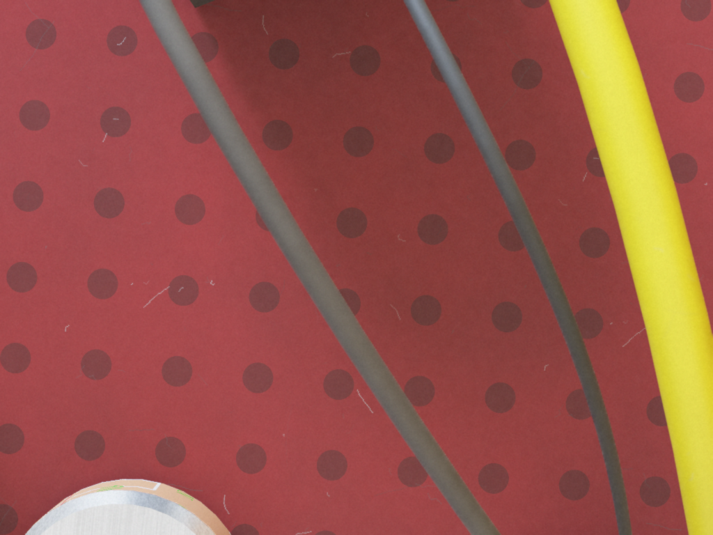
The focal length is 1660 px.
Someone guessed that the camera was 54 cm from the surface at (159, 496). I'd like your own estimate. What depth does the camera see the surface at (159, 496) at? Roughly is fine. The camera sees the surface at (159, 496) at a depth of 57 cm.
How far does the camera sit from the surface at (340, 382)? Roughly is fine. Seen from the camera, the surface at (340, 382) lies at a depth of 60 cm.
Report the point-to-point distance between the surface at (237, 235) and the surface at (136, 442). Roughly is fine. A string stretched from the surface at (237, 235) to the surface at (136, 442) would measure 8 cm.
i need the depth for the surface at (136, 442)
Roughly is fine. The surface at (136, 442) has a depth from the camera of 60 cm.
